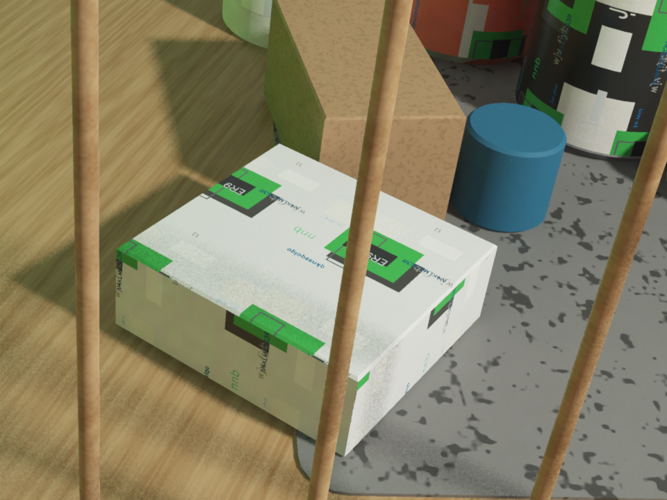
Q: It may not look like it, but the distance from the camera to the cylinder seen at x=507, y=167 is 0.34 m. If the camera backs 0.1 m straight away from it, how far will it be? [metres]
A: 0.44
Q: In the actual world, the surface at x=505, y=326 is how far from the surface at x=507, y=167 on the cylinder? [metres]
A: 0.05
